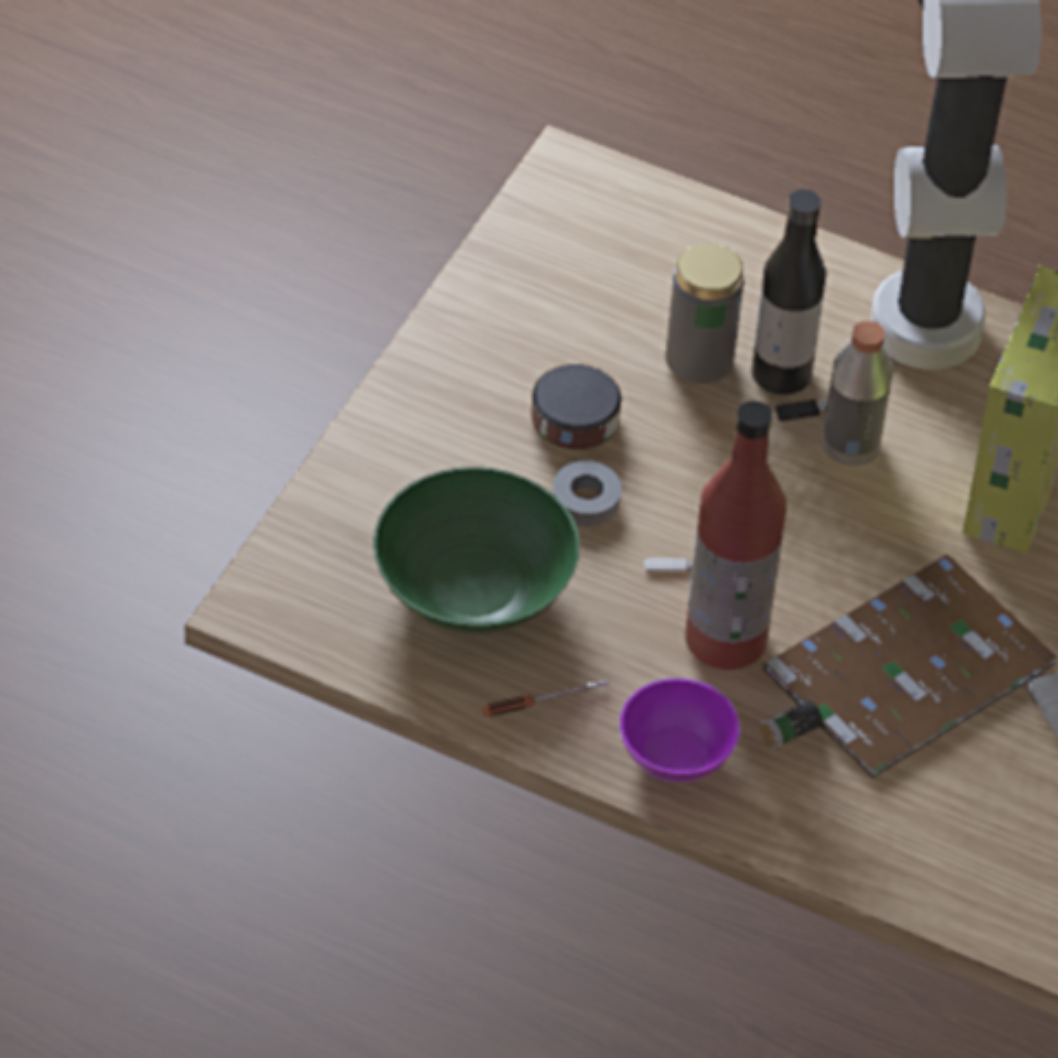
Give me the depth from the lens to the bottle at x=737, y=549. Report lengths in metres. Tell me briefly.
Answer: Looks like 3.47 m.
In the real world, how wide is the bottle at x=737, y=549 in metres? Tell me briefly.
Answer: It measures about 0.07 m.
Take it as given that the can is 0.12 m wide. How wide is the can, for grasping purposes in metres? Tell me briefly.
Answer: 0.12 m
